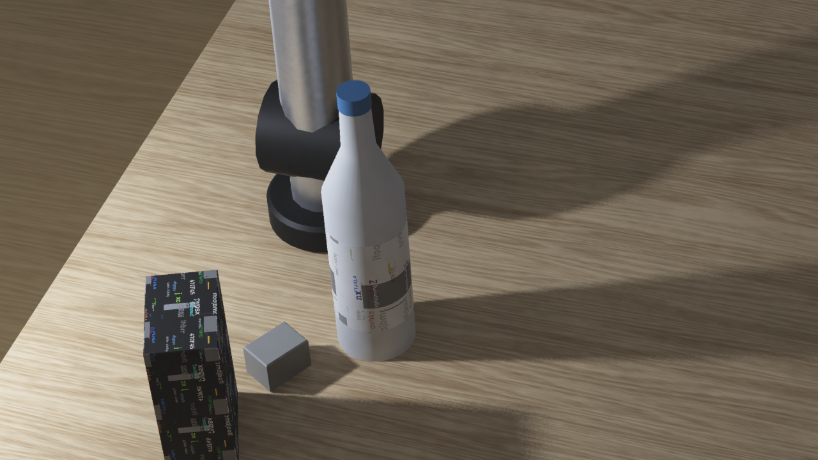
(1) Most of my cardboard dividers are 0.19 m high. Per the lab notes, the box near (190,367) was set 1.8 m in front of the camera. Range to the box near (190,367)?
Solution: You said it's 1.8 m.
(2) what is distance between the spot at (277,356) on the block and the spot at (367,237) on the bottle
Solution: 0.16 m
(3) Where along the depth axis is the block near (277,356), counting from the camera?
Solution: That's 1.95 m.
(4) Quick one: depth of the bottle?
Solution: 1.88 m from the camera.
